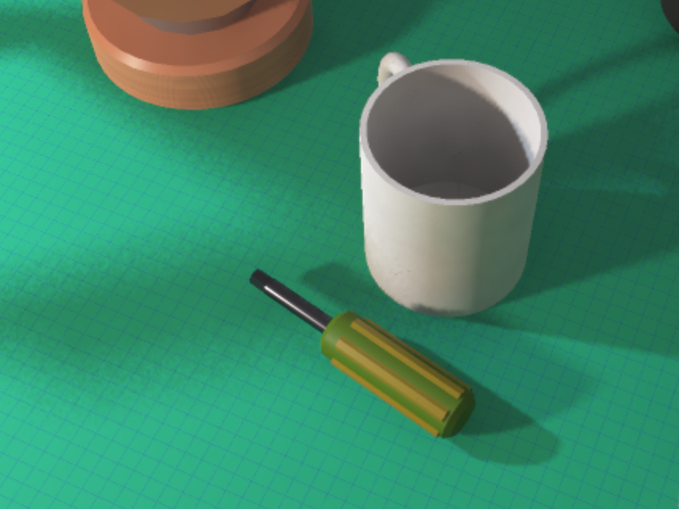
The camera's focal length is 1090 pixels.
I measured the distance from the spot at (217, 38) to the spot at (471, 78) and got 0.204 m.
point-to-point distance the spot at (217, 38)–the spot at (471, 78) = 0.204 m
